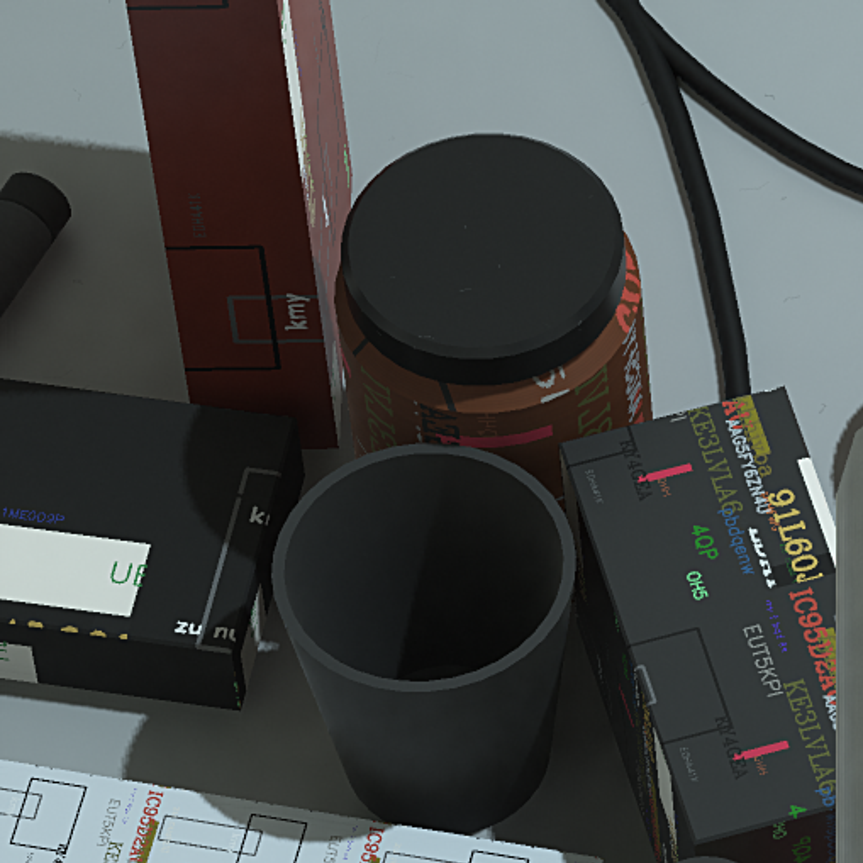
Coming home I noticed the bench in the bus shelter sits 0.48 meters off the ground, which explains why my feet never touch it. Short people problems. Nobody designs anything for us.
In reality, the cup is 0.07 meters wide.
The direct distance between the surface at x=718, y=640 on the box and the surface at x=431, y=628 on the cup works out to 0.11 meters.
